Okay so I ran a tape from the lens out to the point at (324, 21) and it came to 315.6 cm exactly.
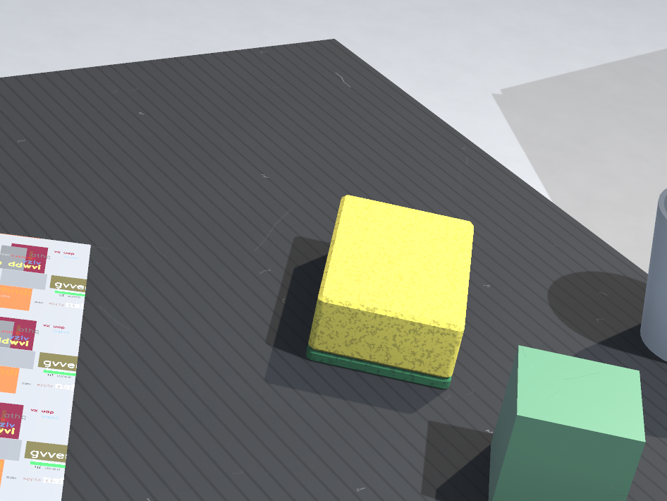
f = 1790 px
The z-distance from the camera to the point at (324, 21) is 315.6 cm.
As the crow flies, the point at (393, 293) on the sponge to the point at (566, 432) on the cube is 14.1 cm.
